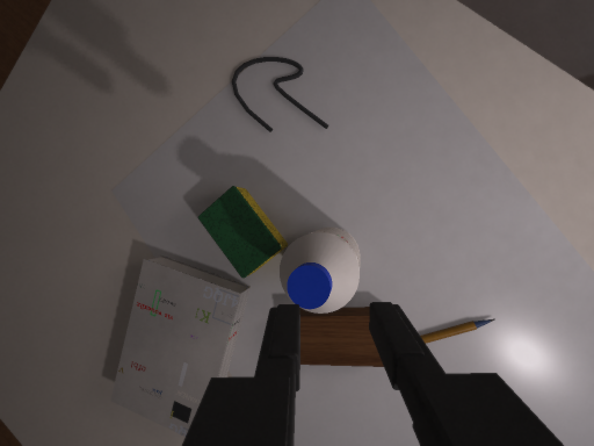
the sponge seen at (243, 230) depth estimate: 0.341 metres
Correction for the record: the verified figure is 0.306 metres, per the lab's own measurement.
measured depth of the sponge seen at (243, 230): 0.306 metres
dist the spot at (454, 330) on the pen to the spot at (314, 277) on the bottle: 0.194 metres
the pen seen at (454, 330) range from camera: 0.291 metres
